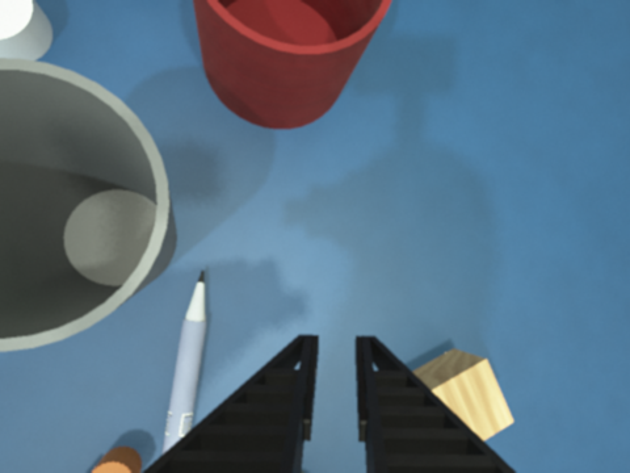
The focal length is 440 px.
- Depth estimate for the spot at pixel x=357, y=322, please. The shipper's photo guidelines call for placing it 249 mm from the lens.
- 235 mm
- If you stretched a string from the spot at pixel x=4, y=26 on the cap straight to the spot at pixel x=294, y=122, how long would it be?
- 129 mm
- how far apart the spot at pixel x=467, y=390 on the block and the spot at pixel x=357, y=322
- 64 mm
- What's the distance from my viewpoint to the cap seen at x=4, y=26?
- 198 mm
